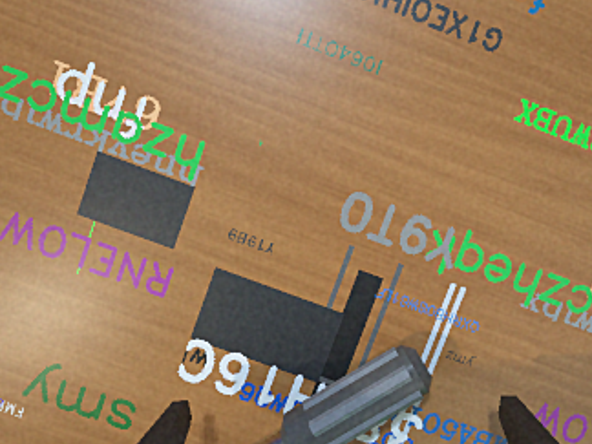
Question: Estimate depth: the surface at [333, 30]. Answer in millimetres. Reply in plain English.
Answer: The surface at [333, 30] sits about 127 millimeters away.

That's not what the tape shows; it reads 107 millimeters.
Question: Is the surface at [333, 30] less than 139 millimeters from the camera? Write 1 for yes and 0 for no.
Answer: 1

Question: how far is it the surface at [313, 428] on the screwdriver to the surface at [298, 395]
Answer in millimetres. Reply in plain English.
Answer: 14 millimeters

